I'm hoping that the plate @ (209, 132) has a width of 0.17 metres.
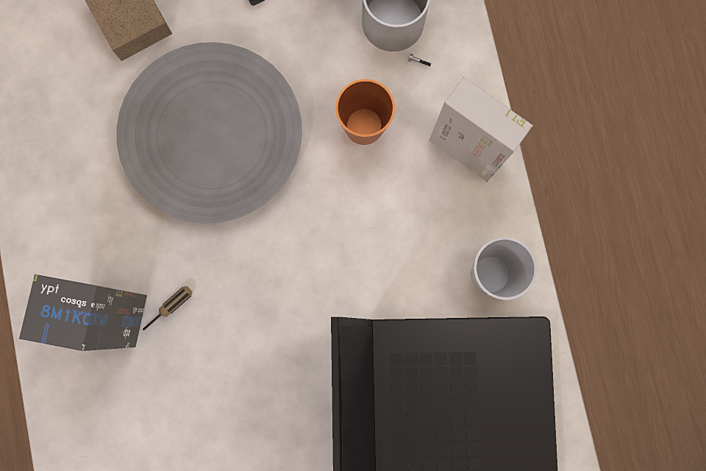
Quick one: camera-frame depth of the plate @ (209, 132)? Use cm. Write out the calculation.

Actual size ≈ 24.6 cm
Opposite edges: (117, 138), (301, 127)
Size in the image = √((301 − 117)² + (138 − 127)²) = 184 px
Focal length ≈ 760 px
Depth = focal length × actual size ÷ size in the image = 760 × 24.6 ÷ 184 = 101.6 cm
